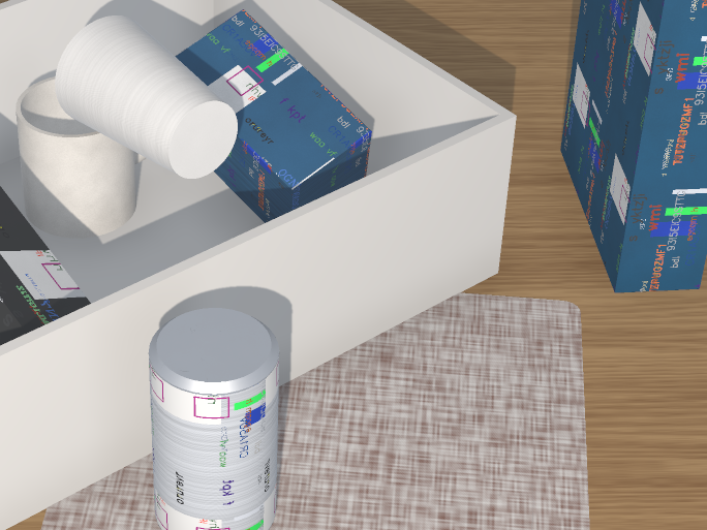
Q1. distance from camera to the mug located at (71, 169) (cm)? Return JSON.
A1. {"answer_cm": 113.6}

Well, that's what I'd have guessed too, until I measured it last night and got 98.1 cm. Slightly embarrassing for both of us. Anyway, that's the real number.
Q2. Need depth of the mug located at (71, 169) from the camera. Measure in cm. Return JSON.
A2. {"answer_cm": 98.1}

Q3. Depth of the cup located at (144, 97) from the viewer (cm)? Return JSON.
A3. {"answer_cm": 91}

